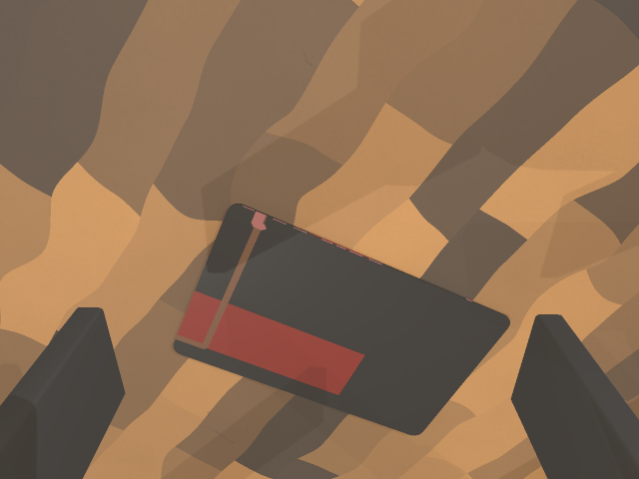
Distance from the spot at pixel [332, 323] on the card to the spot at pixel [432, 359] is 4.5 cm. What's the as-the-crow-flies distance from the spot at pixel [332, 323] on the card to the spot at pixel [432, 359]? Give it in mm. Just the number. 45
